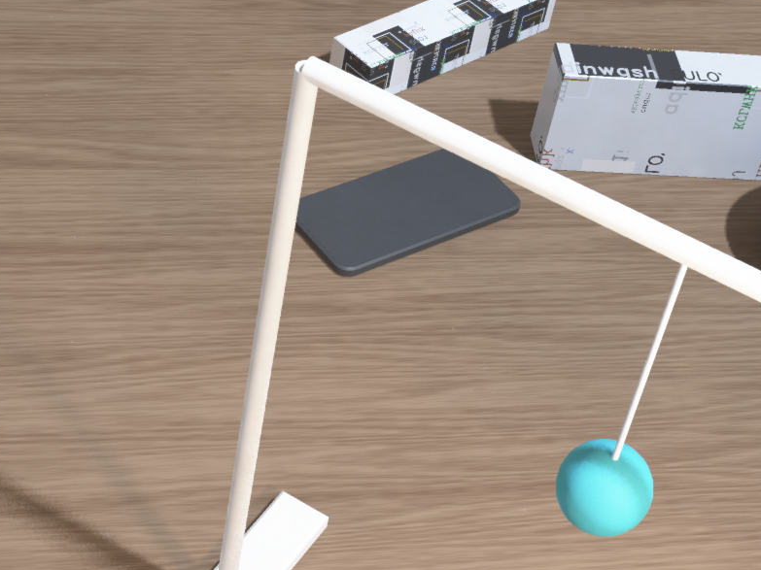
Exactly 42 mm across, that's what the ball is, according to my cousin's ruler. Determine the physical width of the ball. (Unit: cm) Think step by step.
True size = 4.2 cm (your figure)
There's nothing to calculate: the width is 4.2 cm.
